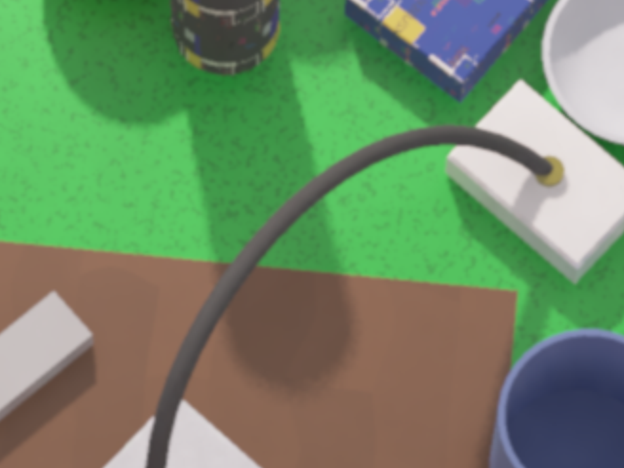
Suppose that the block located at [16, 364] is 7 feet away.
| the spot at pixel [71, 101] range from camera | 7 feet |
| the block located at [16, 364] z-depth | 7 feet |
